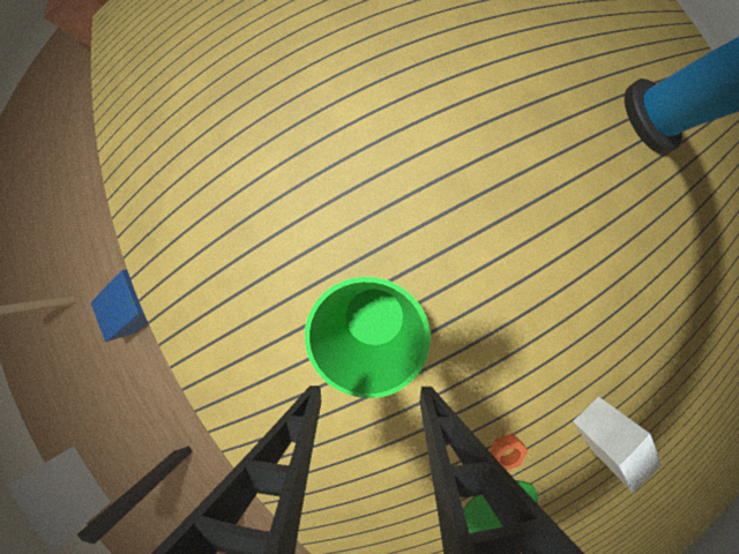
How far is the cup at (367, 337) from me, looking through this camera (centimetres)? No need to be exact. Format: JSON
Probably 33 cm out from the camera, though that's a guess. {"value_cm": 25}
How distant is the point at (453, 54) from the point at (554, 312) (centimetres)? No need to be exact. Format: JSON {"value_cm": 26}
